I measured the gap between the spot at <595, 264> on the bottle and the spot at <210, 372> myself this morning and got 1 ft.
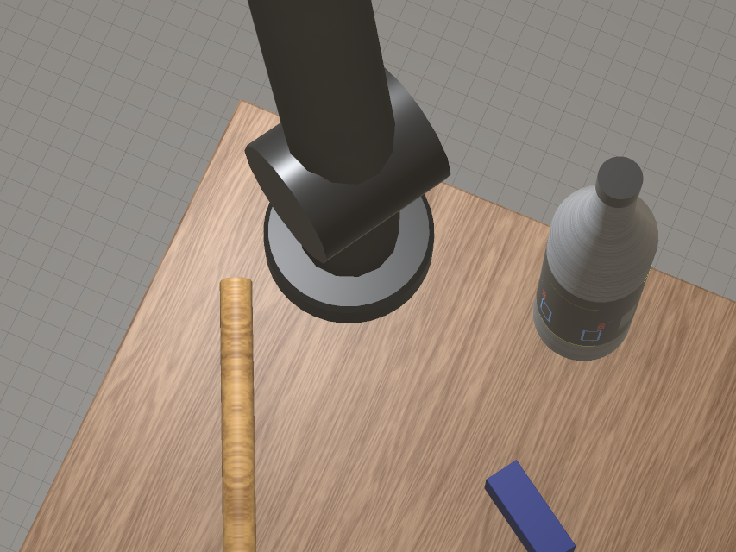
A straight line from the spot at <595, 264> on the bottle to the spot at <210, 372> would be 1 ft long.
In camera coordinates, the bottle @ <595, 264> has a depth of 5 ft.
